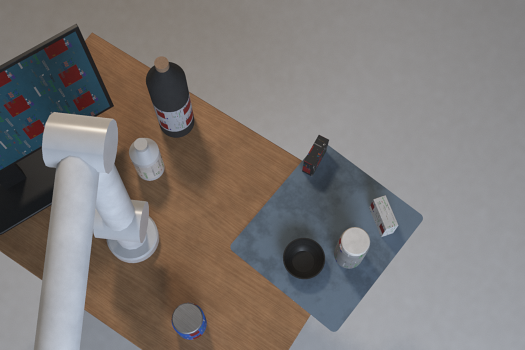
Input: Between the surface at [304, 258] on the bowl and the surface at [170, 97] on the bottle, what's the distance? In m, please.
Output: 0.48 m
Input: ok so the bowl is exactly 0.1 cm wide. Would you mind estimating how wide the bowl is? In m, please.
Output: About 0.1 m, going by the photo. Is 0.1 cm a typo?
